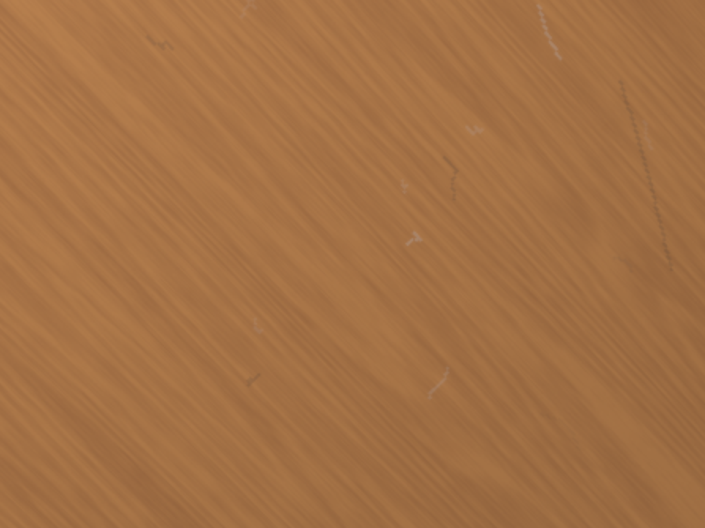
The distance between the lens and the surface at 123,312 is 25.7 centimetres.
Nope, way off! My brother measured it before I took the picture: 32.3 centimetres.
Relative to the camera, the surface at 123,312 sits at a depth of 32.3 centimetres.
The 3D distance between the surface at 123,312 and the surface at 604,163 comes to 15.5 centimetres.
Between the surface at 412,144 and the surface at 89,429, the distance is 13.3 centimetres.
